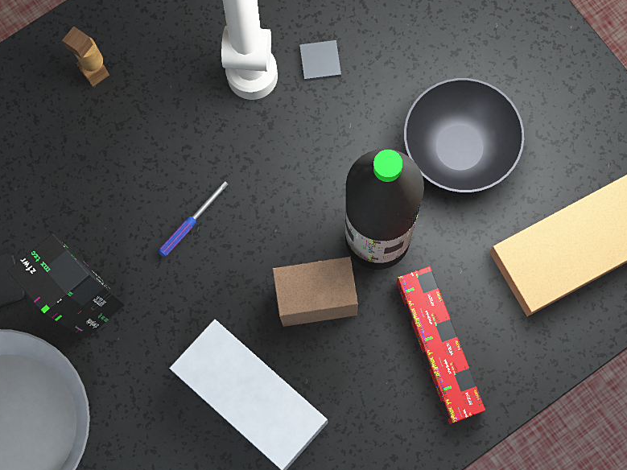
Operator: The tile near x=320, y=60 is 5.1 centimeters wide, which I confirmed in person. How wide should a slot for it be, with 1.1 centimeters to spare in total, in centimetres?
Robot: Going by the figure you gave, it's 6.2 centimeters.
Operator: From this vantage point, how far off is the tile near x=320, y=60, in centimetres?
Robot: Depth: 139.5 centimeters.
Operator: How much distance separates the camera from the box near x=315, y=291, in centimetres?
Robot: 125.6 centimeters from the camera.
